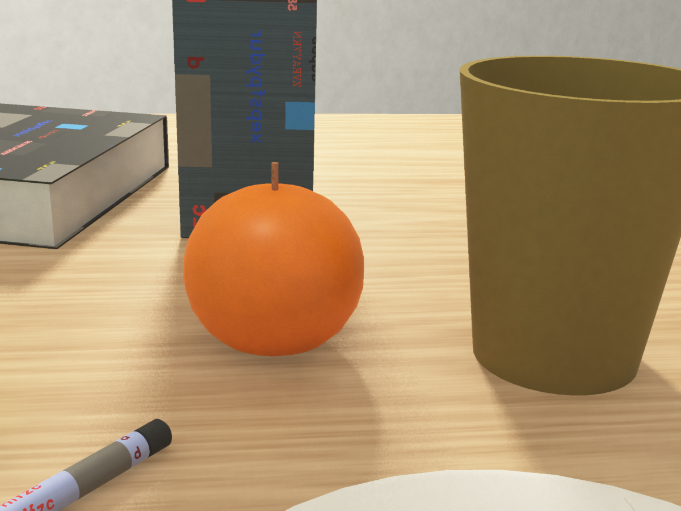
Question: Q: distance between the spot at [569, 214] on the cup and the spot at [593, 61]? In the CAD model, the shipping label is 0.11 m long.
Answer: around 0.09 m

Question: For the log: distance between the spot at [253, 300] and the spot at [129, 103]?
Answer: around 2.918 m

